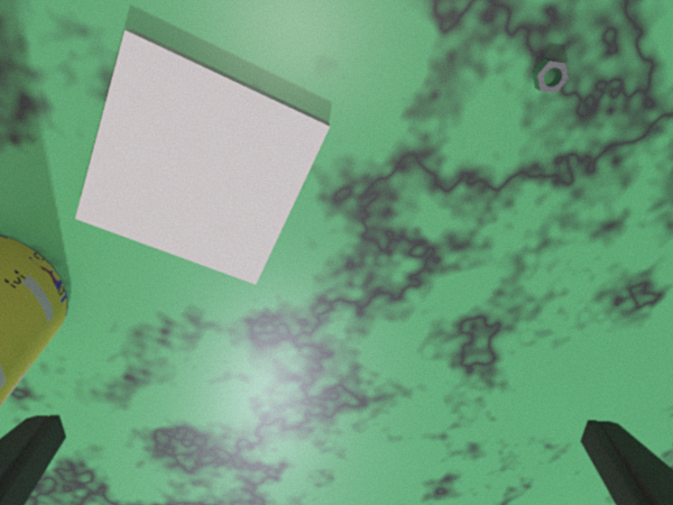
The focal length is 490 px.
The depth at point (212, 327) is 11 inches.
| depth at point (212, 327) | 11 inches. |
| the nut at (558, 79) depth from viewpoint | 9 inches. |
